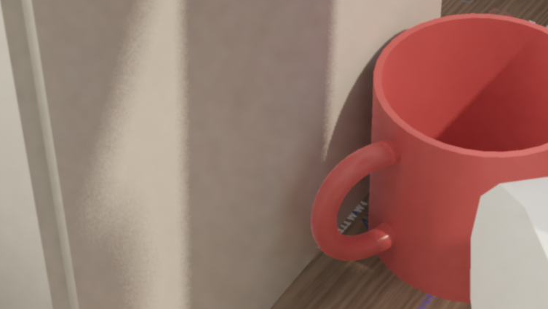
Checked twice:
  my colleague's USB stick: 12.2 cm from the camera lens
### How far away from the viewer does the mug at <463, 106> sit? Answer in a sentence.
I'd estimate 62.5 cm.

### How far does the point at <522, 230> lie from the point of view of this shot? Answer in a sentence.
That's 41.6 cm.

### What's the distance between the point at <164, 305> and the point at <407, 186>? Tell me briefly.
About 11.2 cm.

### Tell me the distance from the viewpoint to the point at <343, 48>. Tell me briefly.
Estimated at 55.3 cm.

